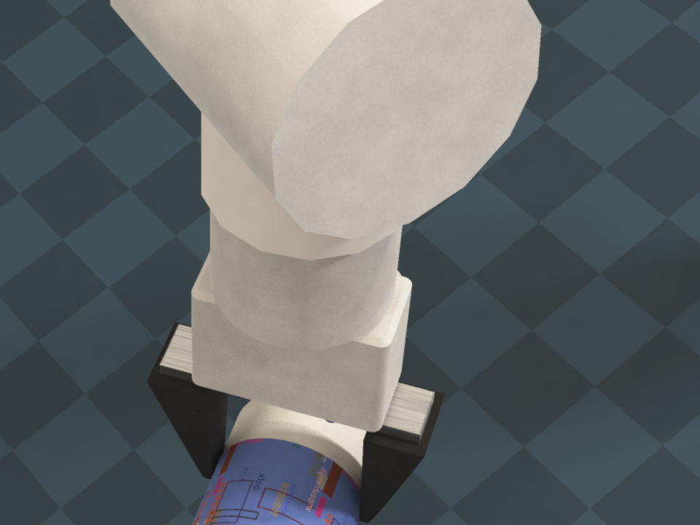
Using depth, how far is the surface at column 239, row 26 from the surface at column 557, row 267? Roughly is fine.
58 cm

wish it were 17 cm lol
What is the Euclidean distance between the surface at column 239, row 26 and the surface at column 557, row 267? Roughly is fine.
58 cm

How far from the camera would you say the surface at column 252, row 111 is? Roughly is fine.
52 cm

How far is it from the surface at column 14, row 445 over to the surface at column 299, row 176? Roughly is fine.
60 cm

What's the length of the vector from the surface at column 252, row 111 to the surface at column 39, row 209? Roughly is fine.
69 cm

